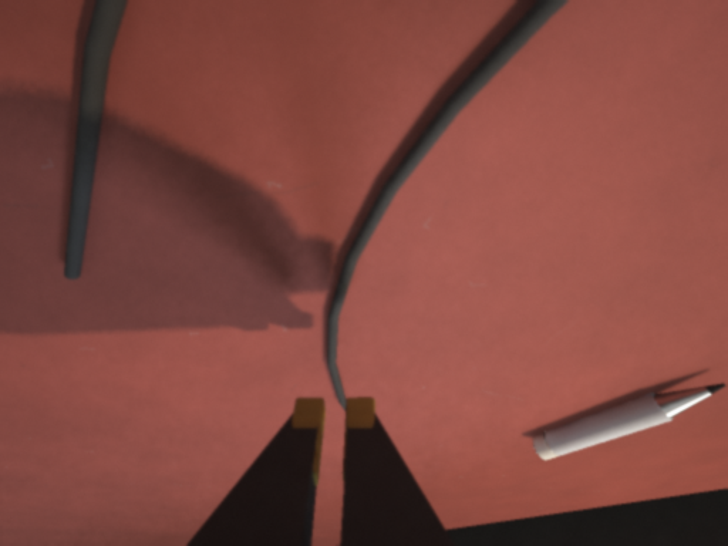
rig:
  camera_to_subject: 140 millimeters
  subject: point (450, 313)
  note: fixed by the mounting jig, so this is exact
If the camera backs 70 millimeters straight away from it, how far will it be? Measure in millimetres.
210 millimeters

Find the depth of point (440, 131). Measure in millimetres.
82 millimeters

